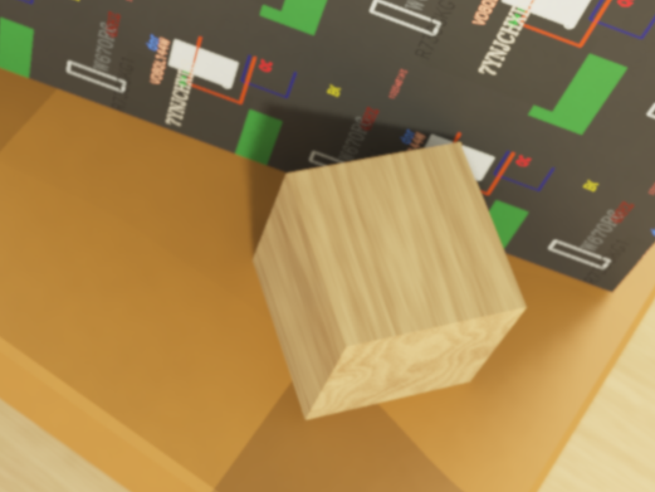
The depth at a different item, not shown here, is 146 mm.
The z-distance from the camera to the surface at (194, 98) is 368 mm.
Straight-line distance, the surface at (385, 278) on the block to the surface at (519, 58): 52 mm.
